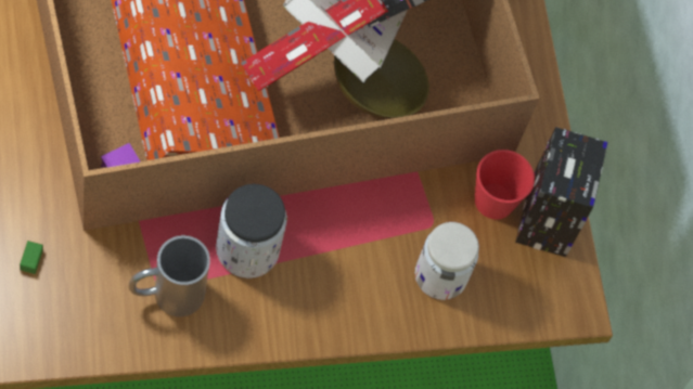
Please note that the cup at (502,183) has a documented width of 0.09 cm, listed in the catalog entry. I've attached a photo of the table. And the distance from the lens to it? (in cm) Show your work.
0.09 cm can't be right, so I'll go by the picture.
Physical span ≈ 8.8 cm
Edge pixels: (476, 205), (523, 158)
Apparent span = sqrt((523 - 476)^2 + (205 - 158)^2) = 66 px
Focal length ≈ 2010 px
Depth = focal length * physical span / apparent span = 2010 * 8.8 / 66 = 268.0 cm
